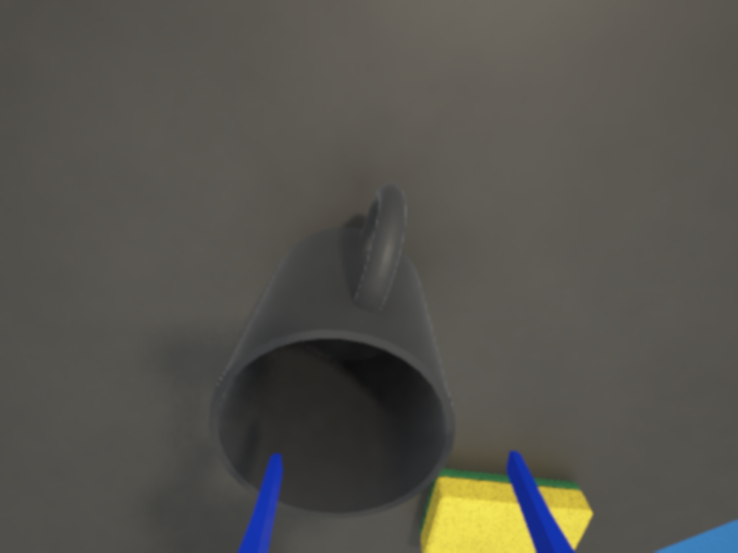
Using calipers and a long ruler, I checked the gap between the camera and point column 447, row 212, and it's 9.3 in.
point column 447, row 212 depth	9.3 in
